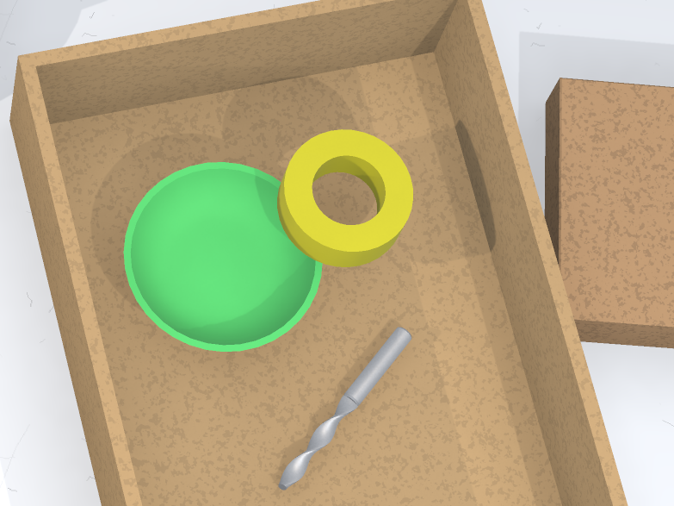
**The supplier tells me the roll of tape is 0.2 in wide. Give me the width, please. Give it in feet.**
Roughly 0.2 ft. The 0.2 in figure must have the wrong number or unit.

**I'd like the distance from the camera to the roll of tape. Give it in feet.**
I'd say 4.3 ft.

